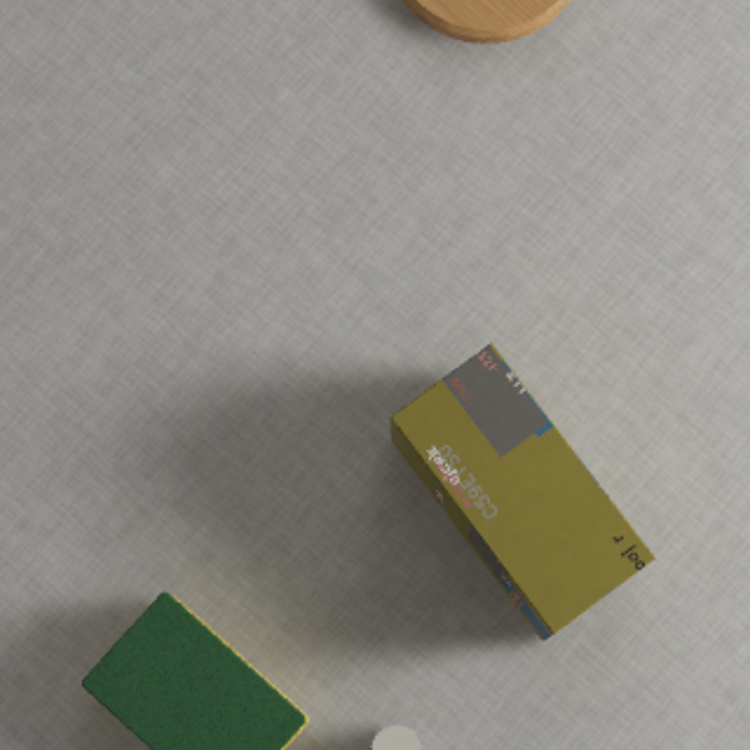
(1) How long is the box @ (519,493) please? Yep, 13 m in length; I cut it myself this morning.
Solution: It looks closer to 13.2cm, so I'd double-check that 13 m.
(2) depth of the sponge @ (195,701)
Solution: roughly 86.5cm
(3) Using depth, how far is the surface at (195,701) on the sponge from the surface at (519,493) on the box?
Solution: roughly 19.2cm
